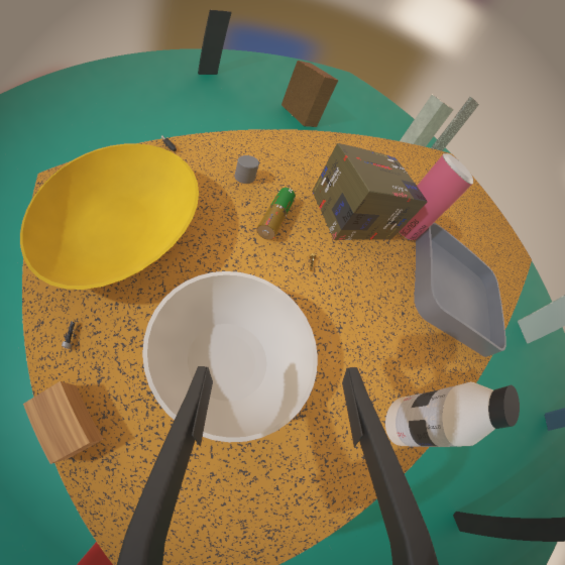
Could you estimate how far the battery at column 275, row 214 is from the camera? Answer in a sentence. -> Its depth is about 0.254 meters.
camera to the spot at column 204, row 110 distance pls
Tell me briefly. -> Around 1.594 meters.
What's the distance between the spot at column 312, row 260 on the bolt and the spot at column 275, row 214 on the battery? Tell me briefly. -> Approximately 0.061 meters.
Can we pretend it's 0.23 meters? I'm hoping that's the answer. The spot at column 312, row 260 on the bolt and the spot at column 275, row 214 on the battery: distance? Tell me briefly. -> ~0.061 meters
